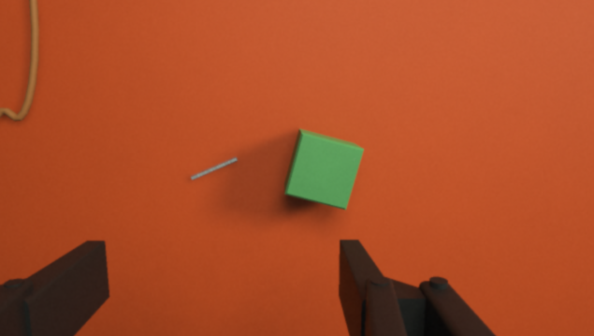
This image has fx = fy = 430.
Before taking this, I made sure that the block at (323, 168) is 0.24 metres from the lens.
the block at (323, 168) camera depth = 0.24 metres
